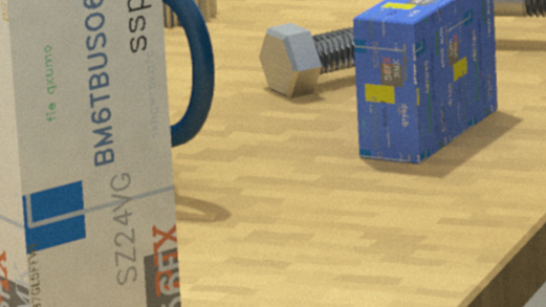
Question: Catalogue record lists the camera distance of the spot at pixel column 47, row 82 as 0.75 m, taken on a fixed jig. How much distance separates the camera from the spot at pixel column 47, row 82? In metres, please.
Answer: 0.75 m

